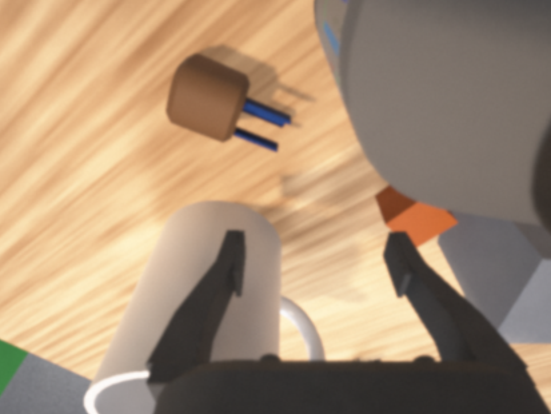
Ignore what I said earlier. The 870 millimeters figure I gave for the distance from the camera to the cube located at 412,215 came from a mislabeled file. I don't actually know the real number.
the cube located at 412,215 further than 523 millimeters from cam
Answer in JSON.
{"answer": false}
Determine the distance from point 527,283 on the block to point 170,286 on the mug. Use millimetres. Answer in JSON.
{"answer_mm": 132}
